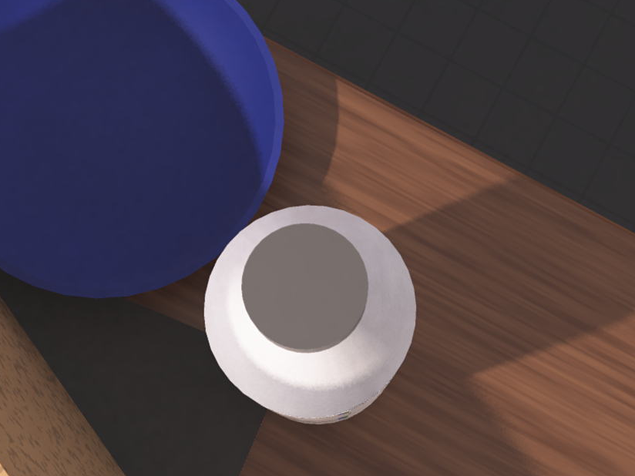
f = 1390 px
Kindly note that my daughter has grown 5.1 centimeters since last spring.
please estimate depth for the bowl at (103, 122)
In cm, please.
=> 52.2
